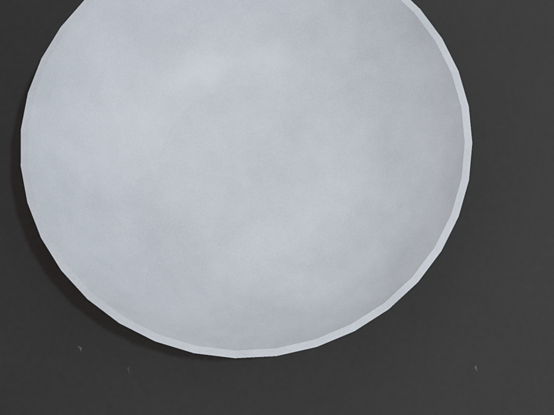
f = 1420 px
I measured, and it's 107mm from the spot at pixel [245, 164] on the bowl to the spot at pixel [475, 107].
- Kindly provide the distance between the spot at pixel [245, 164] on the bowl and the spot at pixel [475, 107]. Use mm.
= 107
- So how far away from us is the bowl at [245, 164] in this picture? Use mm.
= 626
